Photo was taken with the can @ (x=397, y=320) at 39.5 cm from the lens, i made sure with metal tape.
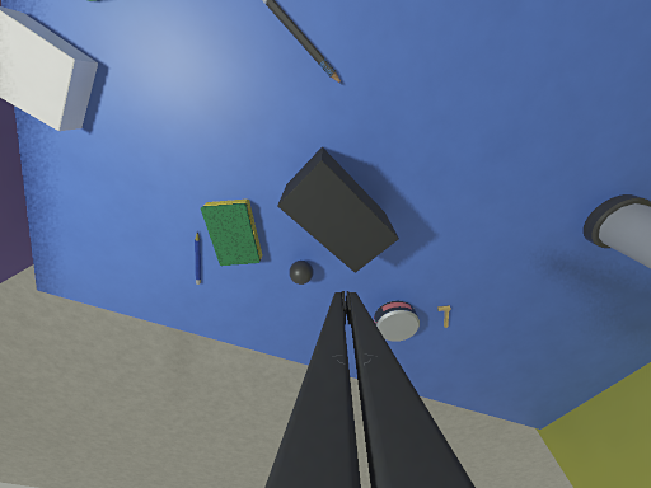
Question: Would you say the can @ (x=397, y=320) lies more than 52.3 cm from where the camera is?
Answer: No

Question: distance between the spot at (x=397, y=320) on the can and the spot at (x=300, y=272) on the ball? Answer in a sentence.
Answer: I get 17 cm.

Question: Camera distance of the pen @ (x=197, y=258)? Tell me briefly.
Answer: 36.2 cm from the camera.

